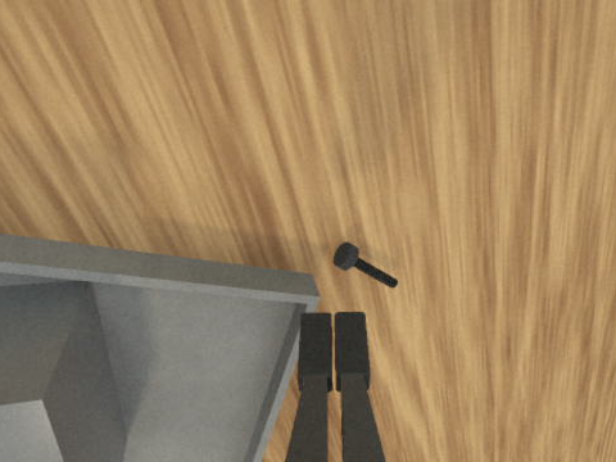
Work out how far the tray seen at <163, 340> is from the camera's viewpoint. approximately 6.2 in
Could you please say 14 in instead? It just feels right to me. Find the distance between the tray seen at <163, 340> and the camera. approximately 6.2 in
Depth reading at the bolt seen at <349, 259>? approximately 5.8 in
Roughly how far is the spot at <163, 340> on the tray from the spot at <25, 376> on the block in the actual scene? approximately 2.1 in
